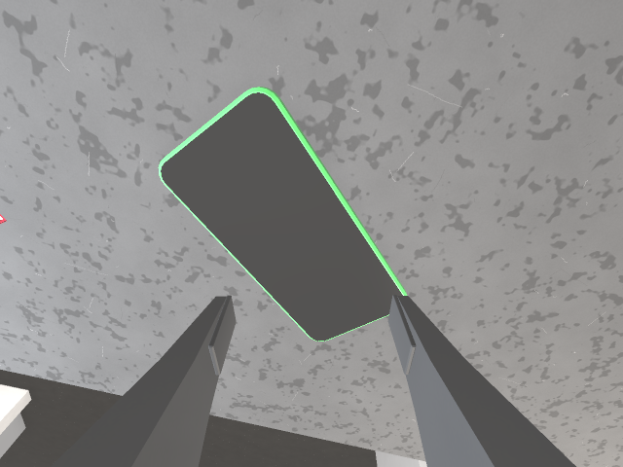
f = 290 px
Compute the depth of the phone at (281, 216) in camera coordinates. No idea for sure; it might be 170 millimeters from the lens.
156 millimeters
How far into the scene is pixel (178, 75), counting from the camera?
131 millimeters
